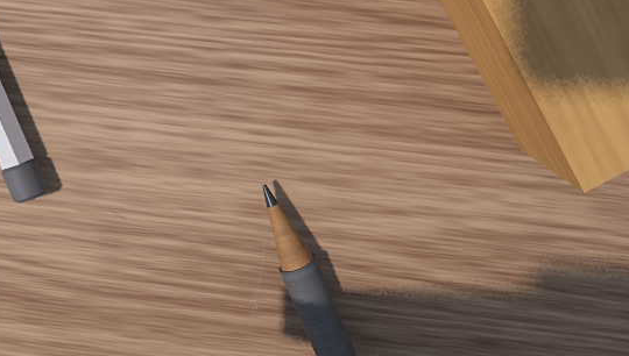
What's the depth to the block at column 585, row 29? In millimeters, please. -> about 125mm
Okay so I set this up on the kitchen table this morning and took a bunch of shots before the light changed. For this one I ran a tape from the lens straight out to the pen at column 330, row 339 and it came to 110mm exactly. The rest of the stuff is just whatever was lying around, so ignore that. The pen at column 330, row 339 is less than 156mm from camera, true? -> yes
